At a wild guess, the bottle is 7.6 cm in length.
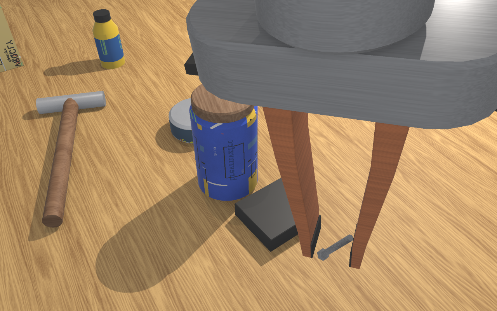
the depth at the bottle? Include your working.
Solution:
Real size ≈ 11.1 cm
Edges: (100, 9), (114, 68)
Size in the image = sqrt((114 - 100)^2 + (68 - 9)^2) = 61 px
Focal length ≈ 460 px
Depth = focal length * real size / size in the image = 460 * 11.1 / 61 = 83.7 cm
